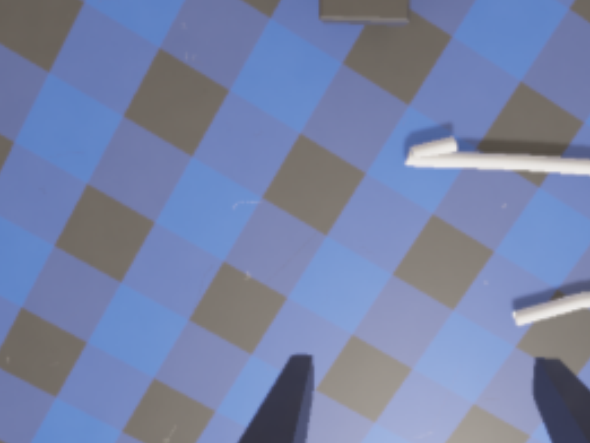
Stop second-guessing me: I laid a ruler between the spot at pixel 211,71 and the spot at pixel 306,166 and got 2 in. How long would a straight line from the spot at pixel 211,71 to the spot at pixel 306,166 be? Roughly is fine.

2 in.

